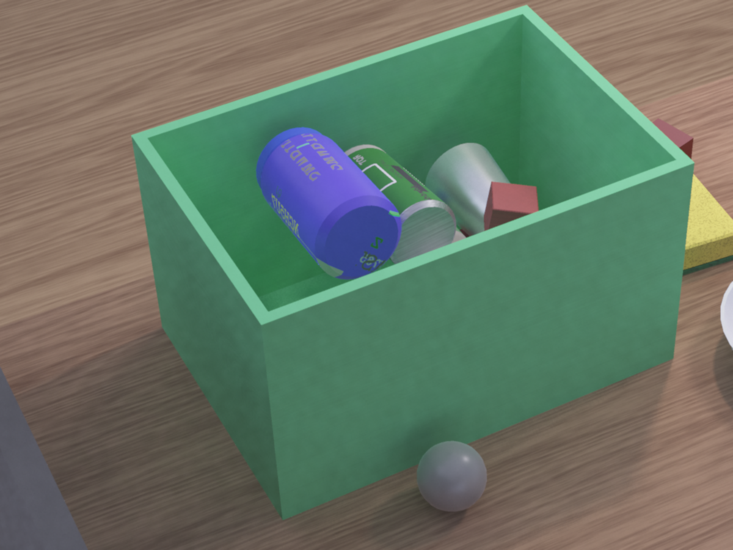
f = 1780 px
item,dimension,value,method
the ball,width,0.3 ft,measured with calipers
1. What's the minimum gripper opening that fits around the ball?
0.3 ft, as you mentioned.
